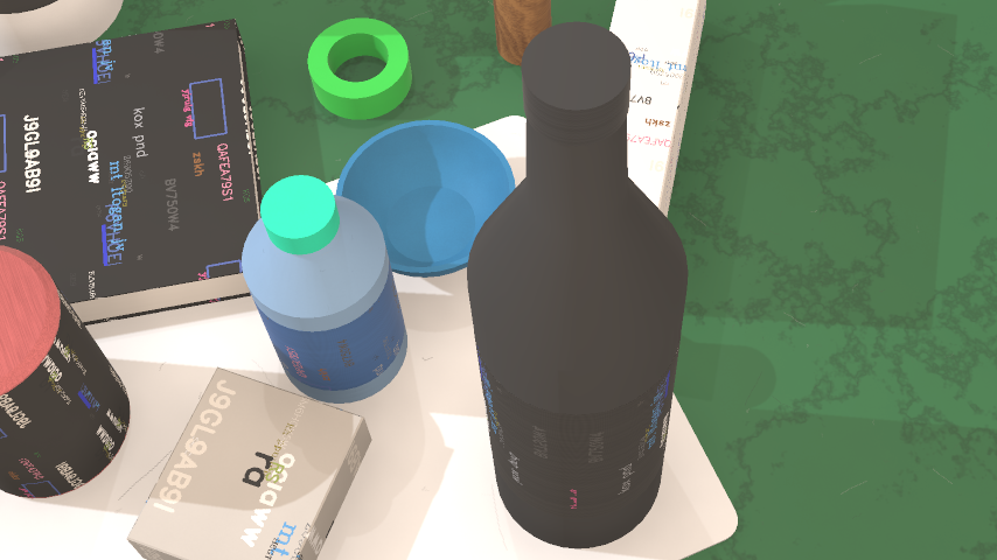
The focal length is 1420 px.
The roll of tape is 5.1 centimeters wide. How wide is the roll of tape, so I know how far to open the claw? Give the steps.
Real size ≈ 5.1 cm (your figure)
There's nothing to calculate: the width is 5.1 cm.
